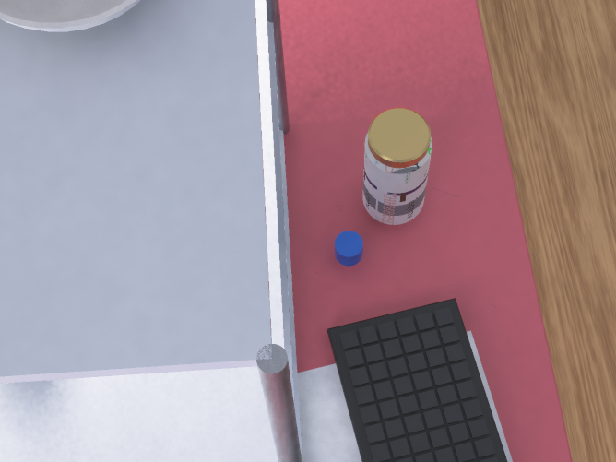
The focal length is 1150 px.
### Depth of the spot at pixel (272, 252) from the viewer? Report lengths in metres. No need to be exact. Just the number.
0.73

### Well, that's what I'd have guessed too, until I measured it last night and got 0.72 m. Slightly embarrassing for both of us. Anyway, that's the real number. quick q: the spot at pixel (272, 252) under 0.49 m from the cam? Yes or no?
no

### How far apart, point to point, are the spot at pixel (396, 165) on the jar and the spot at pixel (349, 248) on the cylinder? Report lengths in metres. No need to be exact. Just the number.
0.12

